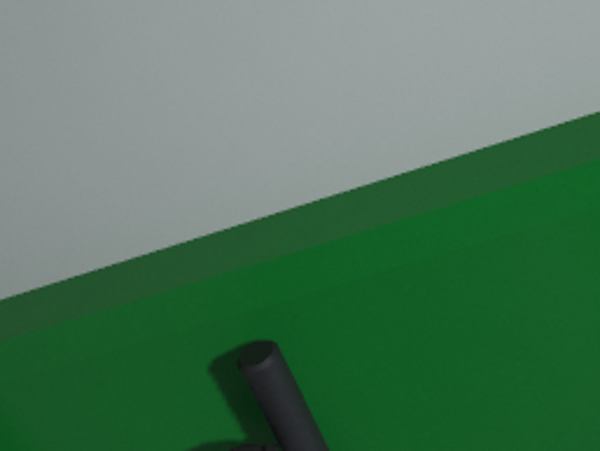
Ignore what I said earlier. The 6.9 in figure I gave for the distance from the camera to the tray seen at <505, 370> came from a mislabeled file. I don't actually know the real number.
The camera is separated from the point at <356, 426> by 5.8 in.
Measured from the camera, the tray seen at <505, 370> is 5.4 in away.
